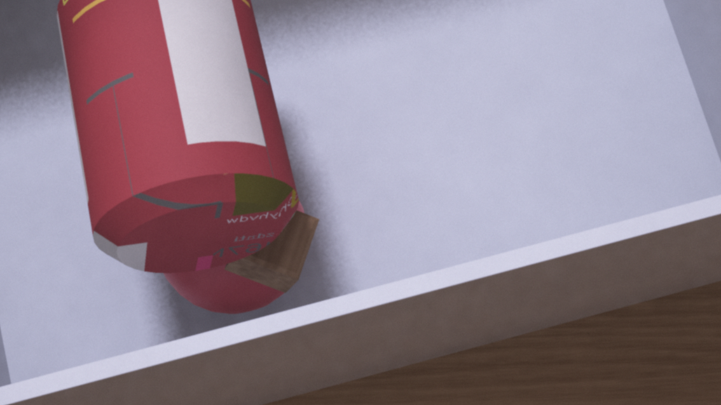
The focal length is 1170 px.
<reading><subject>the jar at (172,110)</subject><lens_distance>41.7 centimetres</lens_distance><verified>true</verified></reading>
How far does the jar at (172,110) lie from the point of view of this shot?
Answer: According to the information above, 41.7 centimetres.
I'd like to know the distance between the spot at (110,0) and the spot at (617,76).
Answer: It comes to 27.5 centimetres.
